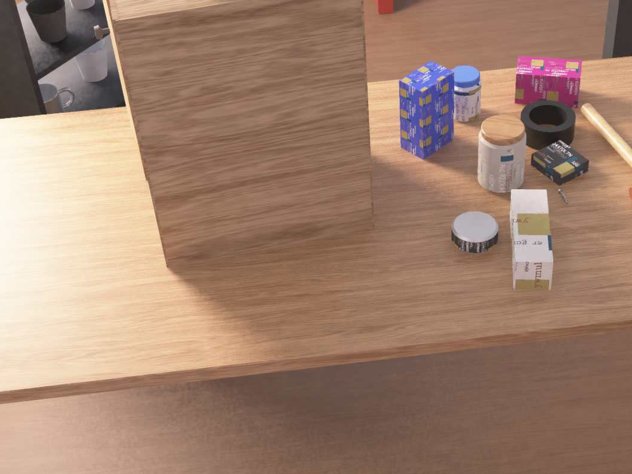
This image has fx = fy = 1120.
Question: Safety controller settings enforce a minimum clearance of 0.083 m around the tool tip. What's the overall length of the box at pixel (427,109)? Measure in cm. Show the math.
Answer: Distance from the camera ≈ 221.2 cm
Edges: (427, 63), (427, 157)
Span in pixels = 157 - 63 = 94 px
Real span = distance from the camera × span in pixels / focal length = 221.2 × 94 / 1120 = 18.6 cm
